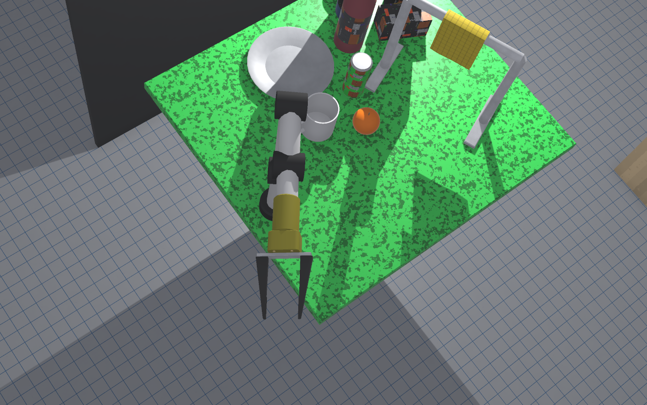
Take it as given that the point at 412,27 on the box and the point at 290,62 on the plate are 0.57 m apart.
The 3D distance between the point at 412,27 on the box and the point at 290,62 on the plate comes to 0.57 m.
